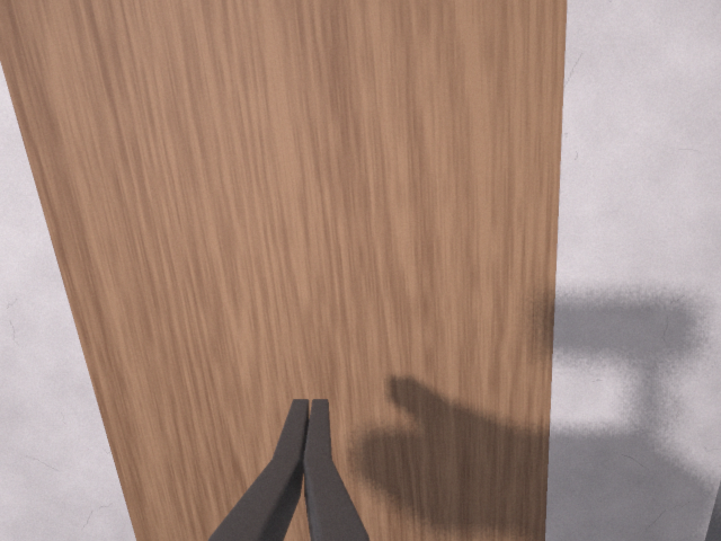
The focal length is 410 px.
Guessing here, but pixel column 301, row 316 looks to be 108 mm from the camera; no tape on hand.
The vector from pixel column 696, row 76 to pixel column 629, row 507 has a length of 216 mm.
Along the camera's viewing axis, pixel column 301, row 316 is 194 mm out.
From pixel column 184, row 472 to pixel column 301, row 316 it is 111 mm.
